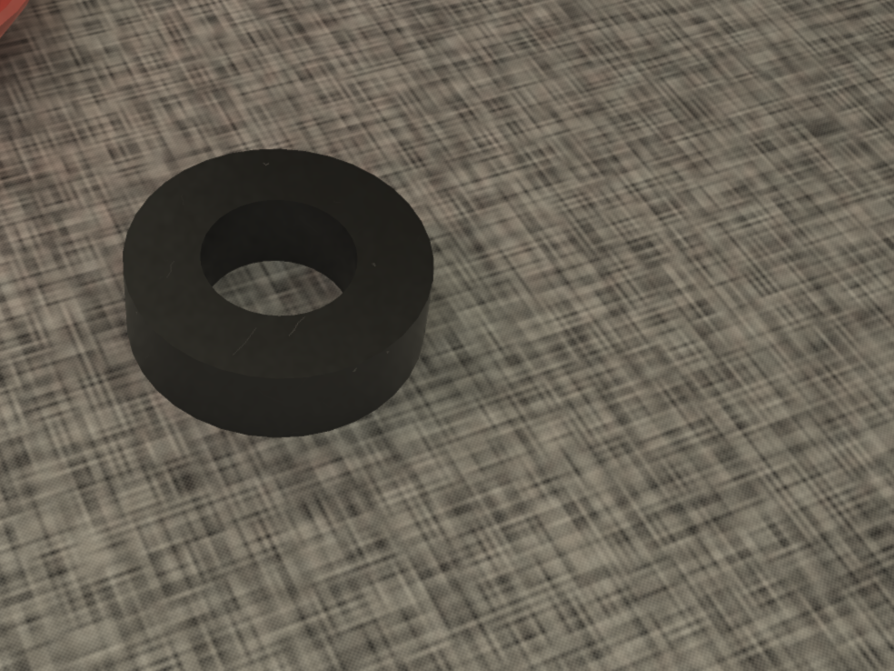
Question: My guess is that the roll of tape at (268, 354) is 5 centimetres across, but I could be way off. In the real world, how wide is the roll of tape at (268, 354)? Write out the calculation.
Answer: Distance: about 29.9 cm
Edge pixels: (124, 293), (431, 293)
Size in the image = 431 - 124 = 307 px
Focal length: about 1500 px
True size = distance * size in the image / focal length = 29.9 * 307 / 1500 = 6.1 cm
